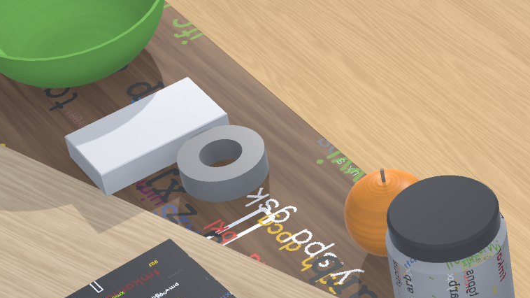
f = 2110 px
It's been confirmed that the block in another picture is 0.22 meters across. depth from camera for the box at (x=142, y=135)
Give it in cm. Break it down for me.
Actual span ≈ 11.1 cm
Edges: (81, 168), (215, 102)
Span in pixels = √((215 − 81)² + (168 − 102)²) = 149 px
Distance from the camera = focal length × actual span / span in pixels = 2110 × 11.1 / 149 = 157.2 cm
